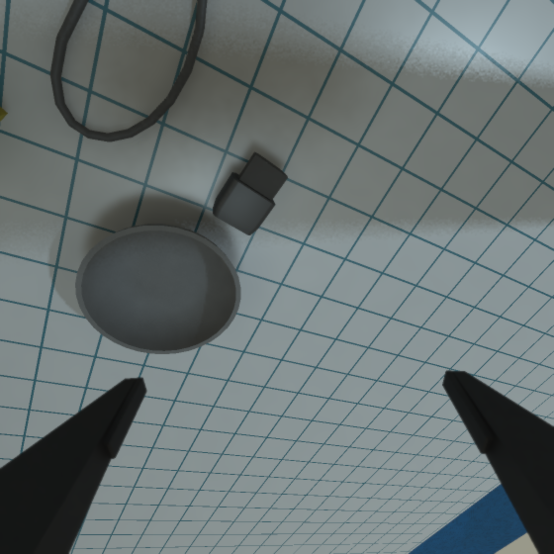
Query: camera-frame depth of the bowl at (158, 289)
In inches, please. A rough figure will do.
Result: 9
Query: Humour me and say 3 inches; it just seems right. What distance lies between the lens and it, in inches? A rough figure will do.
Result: 9
